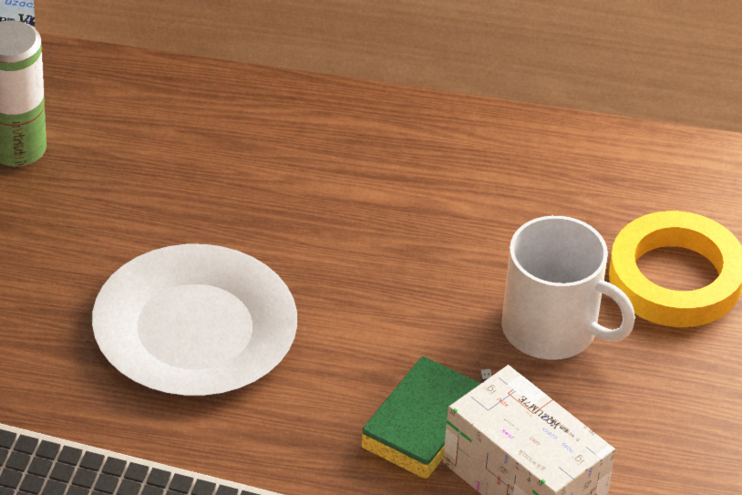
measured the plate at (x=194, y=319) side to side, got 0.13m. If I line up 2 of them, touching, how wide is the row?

0.26m

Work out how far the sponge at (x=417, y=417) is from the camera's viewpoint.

1.85m

